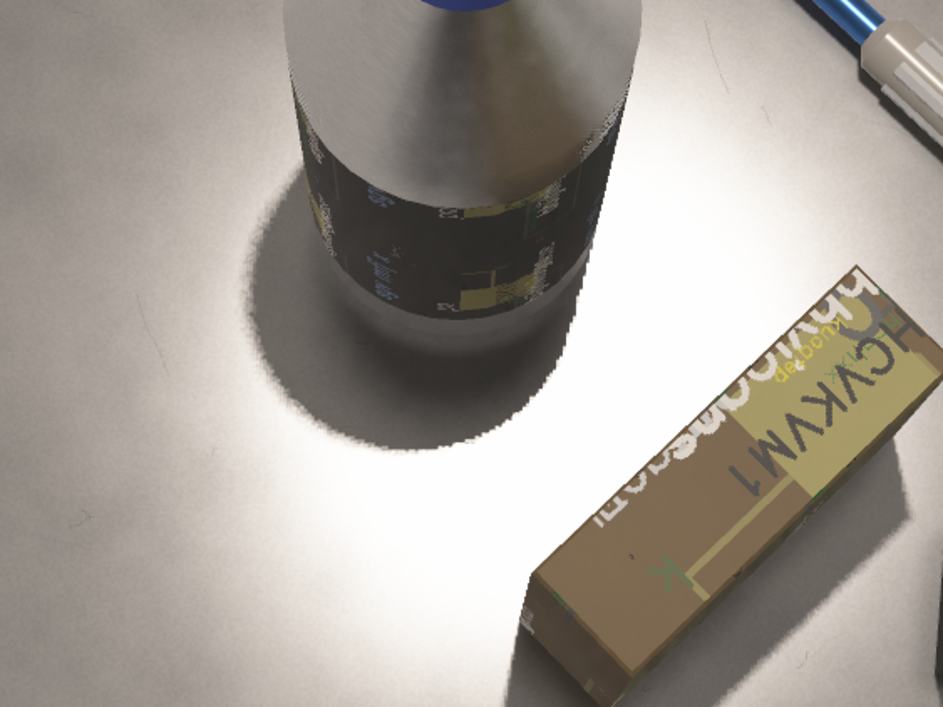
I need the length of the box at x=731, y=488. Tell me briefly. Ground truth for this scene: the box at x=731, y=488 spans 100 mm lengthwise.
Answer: Along its longest axis, the box at x=731, y=488 measures 100 mm.
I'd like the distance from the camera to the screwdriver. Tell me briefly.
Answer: The range from the camera to the screwdriver is 584 mm.
